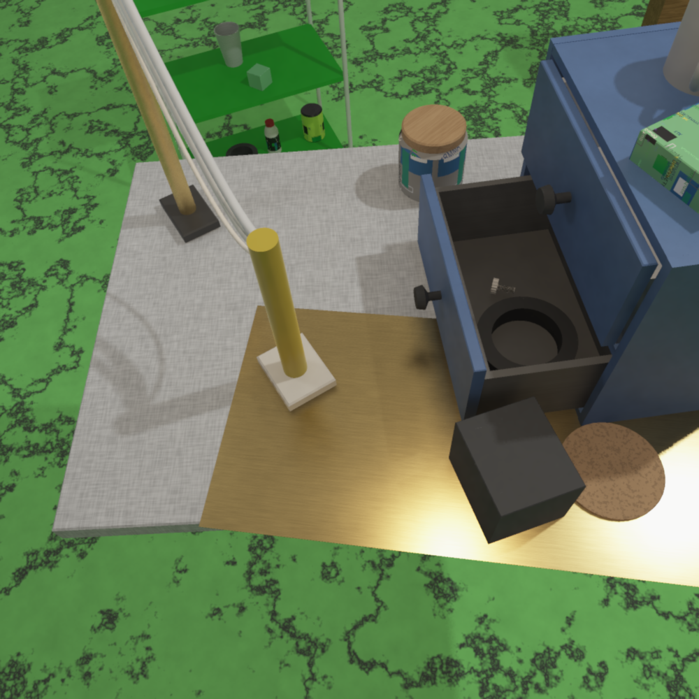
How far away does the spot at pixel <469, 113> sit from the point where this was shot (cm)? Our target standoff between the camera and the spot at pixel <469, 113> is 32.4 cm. Roughly 222.8 cm.
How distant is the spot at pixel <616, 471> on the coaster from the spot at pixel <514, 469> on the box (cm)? Roughly 14.6 cm.
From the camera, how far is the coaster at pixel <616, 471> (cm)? Roughly 62.6 cm.
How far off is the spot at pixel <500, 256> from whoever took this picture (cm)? Roughly 77.6 cm.
